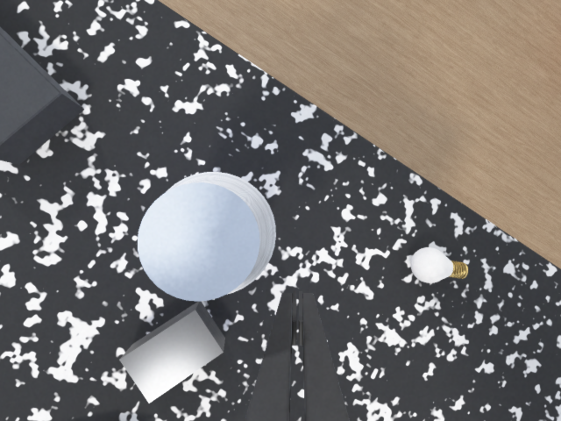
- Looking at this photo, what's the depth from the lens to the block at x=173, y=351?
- 20.4 cm
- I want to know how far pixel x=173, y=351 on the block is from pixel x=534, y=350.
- 26.9 cm
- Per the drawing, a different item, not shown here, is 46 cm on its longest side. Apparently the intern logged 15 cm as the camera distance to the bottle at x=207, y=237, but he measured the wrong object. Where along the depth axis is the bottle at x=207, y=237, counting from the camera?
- 8.8 cm
